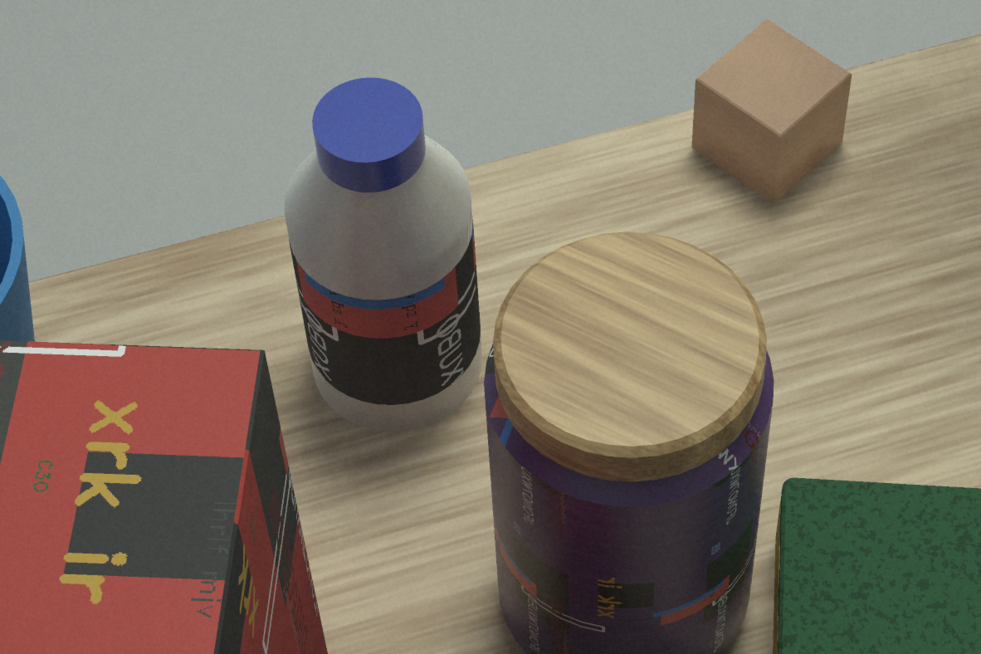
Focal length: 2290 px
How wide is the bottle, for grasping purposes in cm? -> 5.2 centimeters
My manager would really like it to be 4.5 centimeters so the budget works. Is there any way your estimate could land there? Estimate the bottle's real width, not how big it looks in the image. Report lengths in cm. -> 5.2 centimeters
